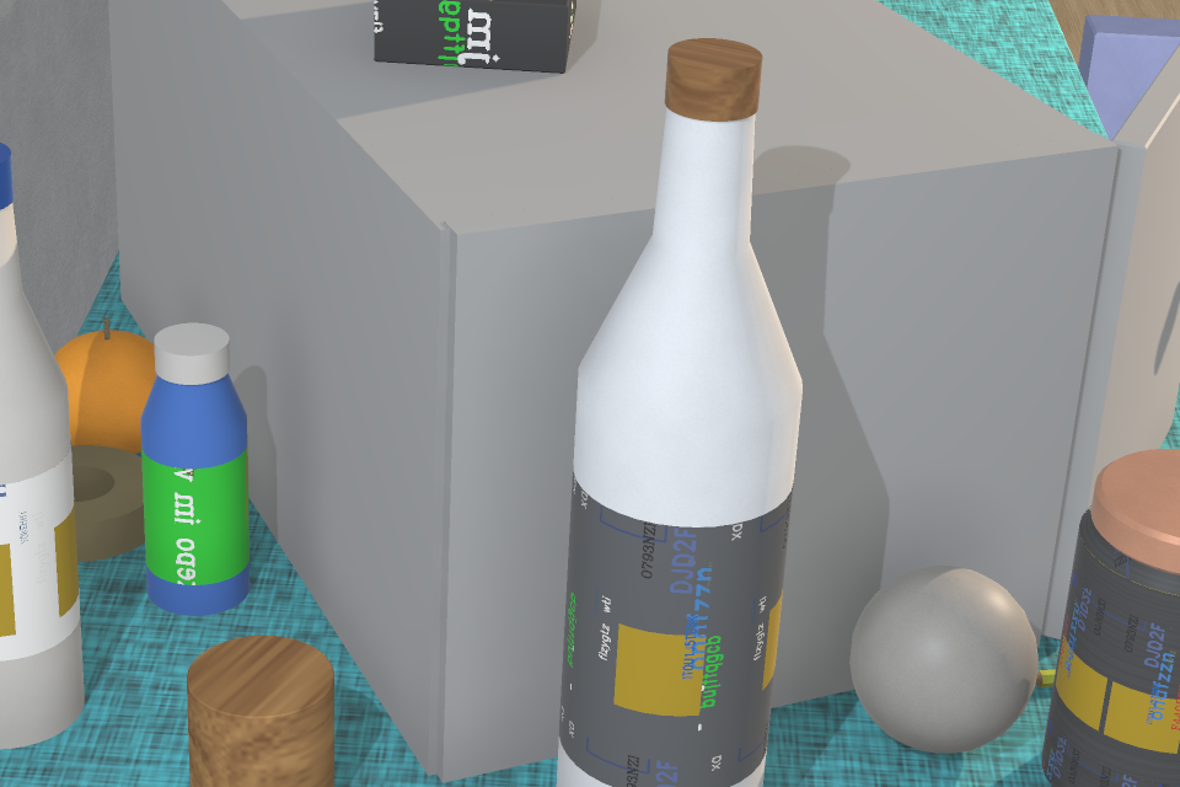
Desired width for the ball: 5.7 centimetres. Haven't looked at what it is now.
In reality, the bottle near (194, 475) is 4.2 centimetres wide.
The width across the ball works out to 7.1 centimetres.
